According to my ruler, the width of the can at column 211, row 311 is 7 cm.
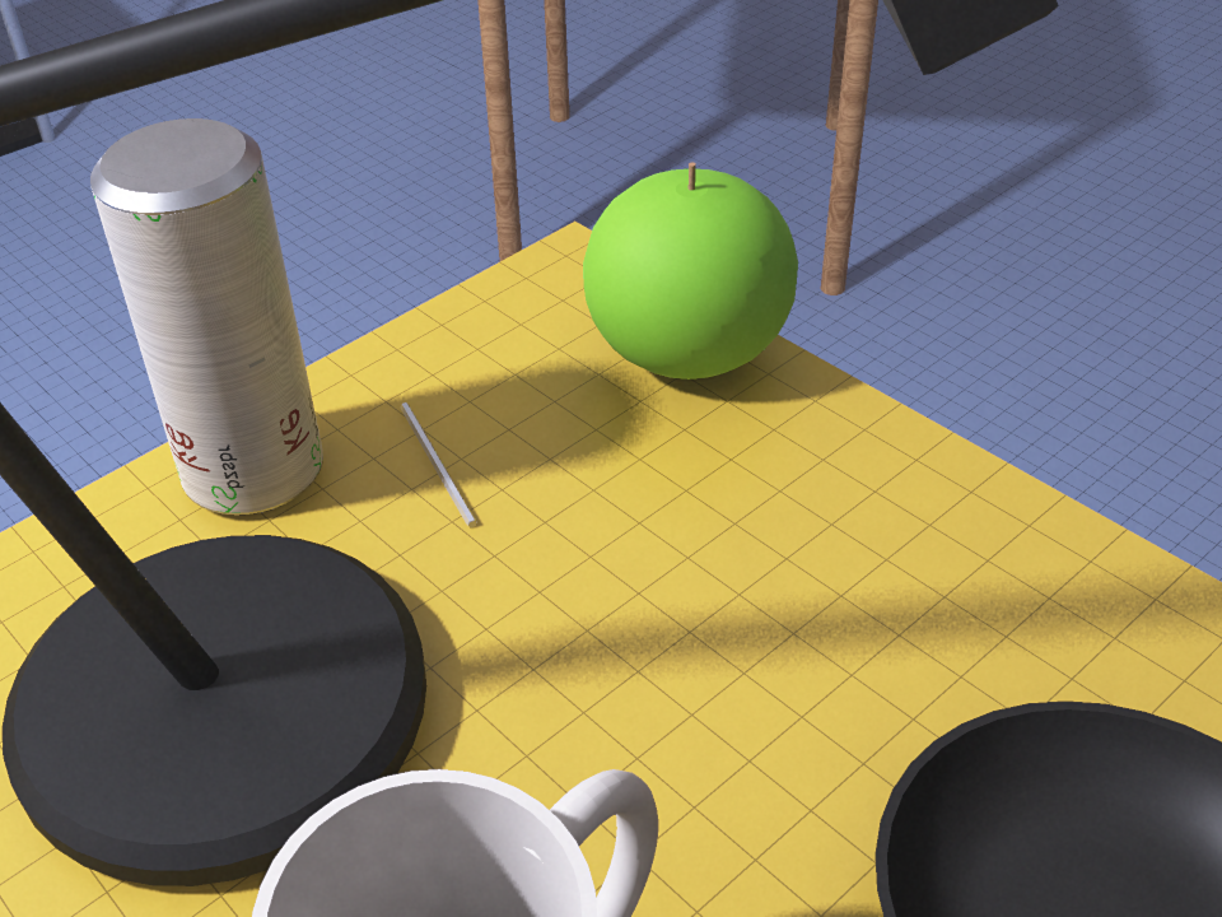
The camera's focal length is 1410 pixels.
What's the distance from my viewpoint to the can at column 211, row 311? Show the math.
Physical size ≈ 7.0 cm (from the question)
Opposite edges: (138, 339), (289, 293)
Size in the image = √((289 - 138)² + (339 - 293)²) = 158 px
Distance from the camera = focal length × physical size / size in the image = 1410 × 7.0 / 158 = 62.5 cm
